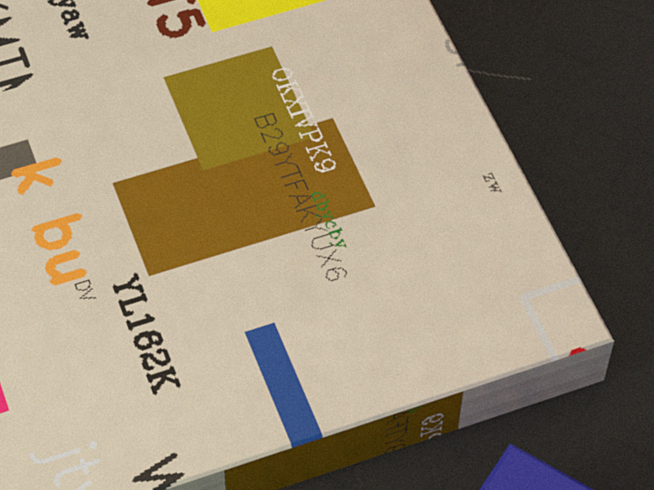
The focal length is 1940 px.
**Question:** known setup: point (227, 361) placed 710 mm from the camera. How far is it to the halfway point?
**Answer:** 355 mm

